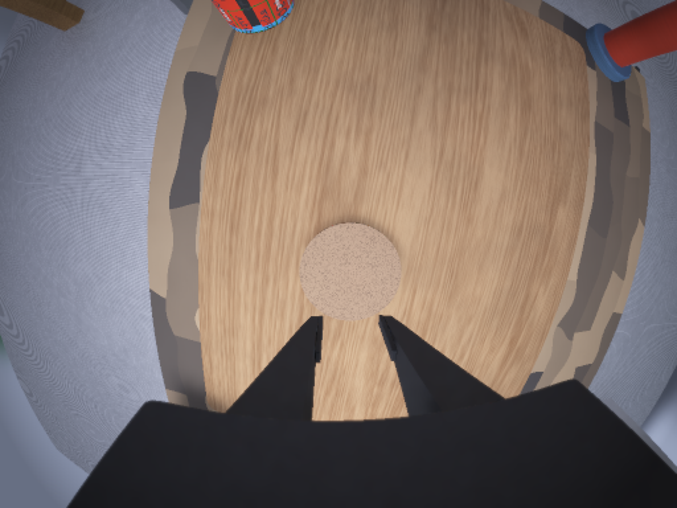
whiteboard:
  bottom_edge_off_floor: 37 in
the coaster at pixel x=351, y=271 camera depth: 10.1 in
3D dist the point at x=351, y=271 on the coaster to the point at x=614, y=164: 15.1 in
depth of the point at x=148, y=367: 52.5 in
